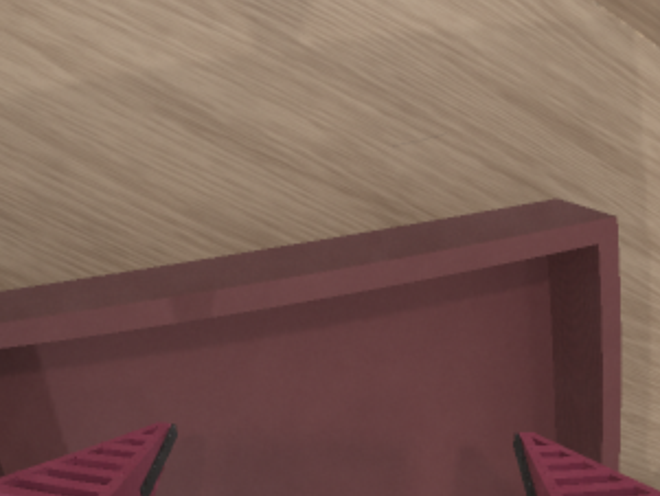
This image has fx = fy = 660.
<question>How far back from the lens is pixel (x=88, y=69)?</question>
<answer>19.8 cm.</answer>
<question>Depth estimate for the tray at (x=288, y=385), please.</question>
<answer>22.6 cm.</answer>
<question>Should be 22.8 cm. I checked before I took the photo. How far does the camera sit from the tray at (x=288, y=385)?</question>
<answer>22.8 cm.</answer>
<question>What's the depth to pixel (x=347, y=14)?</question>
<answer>20.7 cm.</answer>
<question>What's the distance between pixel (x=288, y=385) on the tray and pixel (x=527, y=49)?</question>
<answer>14.5 cm.</answer>
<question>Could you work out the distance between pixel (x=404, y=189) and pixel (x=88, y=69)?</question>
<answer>11.3 cm.</answer>
